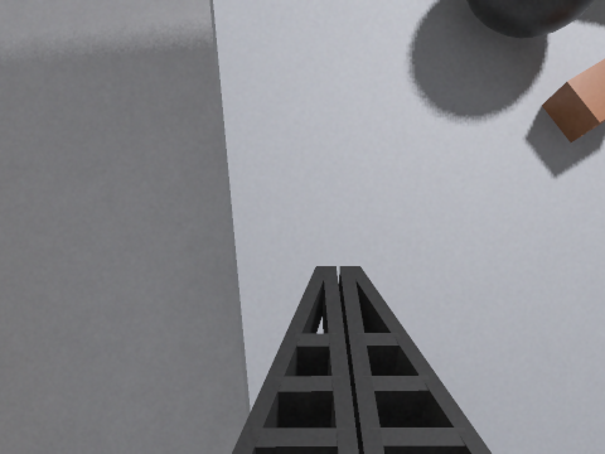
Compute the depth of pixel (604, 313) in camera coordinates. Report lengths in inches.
around 9.8 inches
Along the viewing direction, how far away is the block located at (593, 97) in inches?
around 9.7 inches
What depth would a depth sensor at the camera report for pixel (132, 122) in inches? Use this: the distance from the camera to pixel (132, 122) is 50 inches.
50 inches
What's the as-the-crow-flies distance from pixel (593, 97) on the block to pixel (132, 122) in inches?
around 46.3 inches
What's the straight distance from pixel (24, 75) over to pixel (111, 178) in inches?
around 14.3 inches
